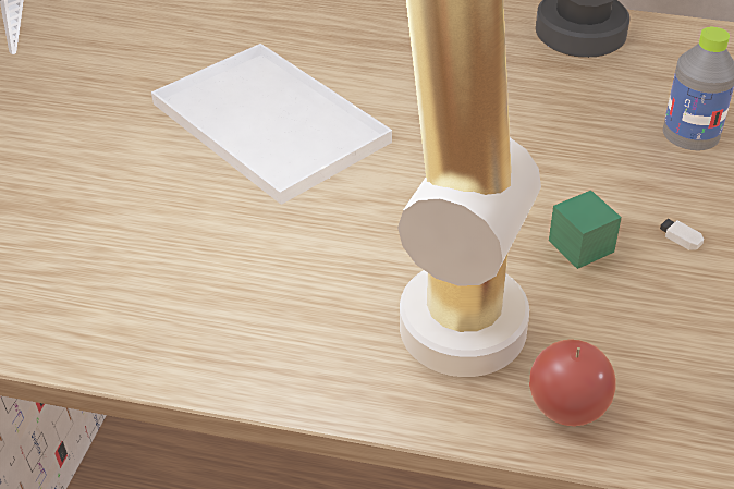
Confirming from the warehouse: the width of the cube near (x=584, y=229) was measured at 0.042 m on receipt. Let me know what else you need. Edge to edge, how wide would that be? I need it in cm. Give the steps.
Real size: about 4.2 cm (given)
No estimate is needed, so the answer is 4.2 cm.
